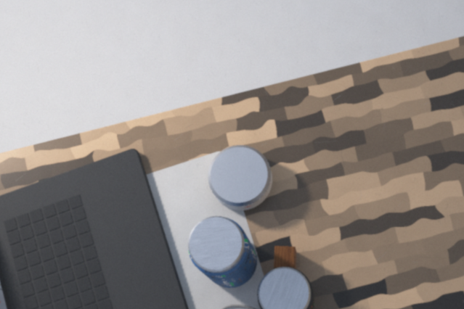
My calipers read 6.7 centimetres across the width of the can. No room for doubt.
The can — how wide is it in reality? 6.7 centimetres.
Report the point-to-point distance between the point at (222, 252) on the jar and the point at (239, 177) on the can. 12.5 centimetres.
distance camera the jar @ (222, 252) 70.5 centimetres.
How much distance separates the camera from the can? 81 centimetres.
